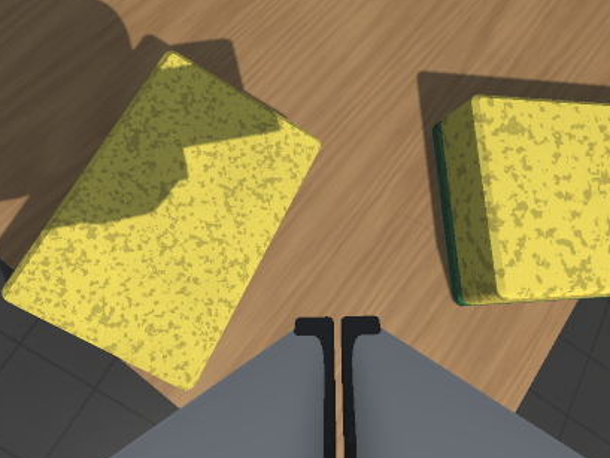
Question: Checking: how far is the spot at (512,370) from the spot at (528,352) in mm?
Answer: As the crow flies, the spot at (512,370) to the spot at (528,352) is 10 mm.

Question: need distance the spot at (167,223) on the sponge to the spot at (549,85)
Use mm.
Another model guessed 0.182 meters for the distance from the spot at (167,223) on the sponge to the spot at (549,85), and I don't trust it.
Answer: The Euclidean distance from the spot at (167,223) on the sponge to the spot at (549,85) measures 181 mm.

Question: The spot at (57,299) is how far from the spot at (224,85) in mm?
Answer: Going straight from the spot at (224,85) to the spot at (57,299) covers 80 mm.

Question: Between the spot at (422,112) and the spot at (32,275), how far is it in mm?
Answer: In the real scene, the spot at (32,275) and the spot at (422,112) are separated by 153 mm, point to point.

